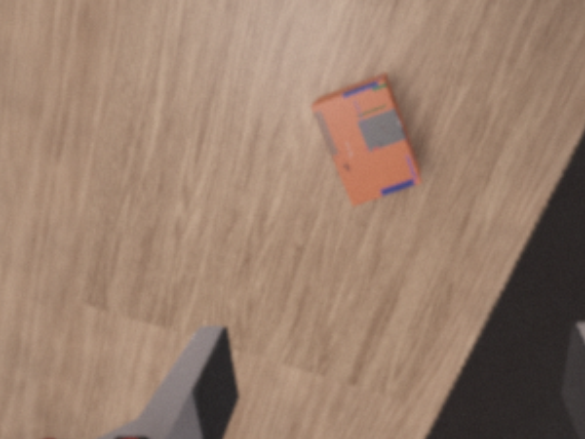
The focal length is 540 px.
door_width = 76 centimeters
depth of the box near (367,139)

The depth of the box near (367,139) is 41 centimeters.

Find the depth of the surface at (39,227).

The depth of the surface at (39,227) is 55 centimeters.

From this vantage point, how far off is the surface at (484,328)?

The z-distance from the camera to the surface at (484,328) is 145 centimeters.

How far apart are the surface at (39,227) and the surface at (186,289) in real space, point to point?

Going straight from the surface at (39,227) to the surface at (186,289) covers 14 centimeters.

